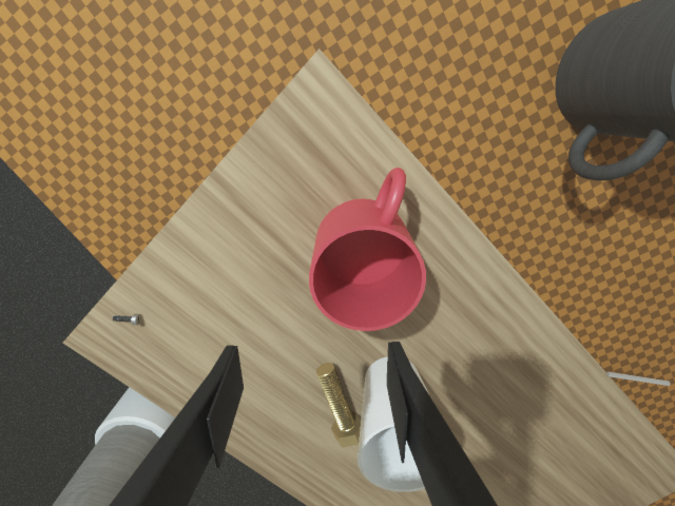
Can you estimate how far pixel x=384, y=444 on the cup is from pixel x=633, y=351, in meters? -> 0.275
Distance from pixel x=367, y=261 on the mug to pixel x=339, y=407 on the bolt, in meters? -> 0.158
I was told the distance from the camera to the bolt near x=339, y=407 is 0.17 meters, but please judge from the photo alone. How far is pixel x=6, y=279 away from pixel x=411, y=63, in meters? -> 1.635
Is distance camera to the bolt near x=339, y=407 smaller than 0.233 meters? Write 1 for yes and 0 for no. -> 0
